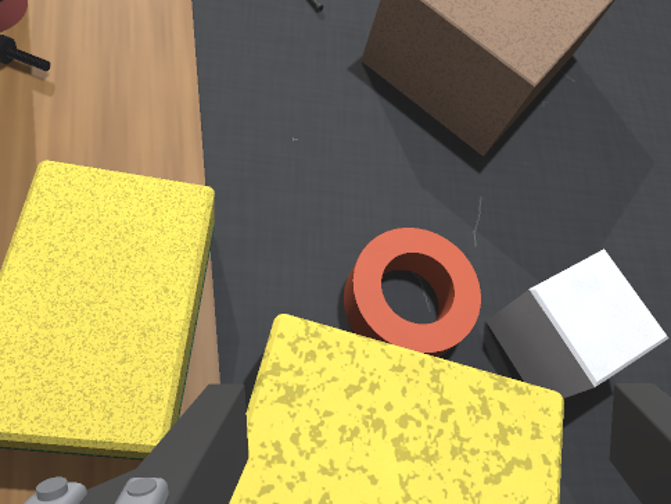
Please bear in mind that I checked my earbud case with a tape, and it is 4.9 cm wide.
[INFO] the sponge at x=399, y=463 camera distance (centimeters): 19
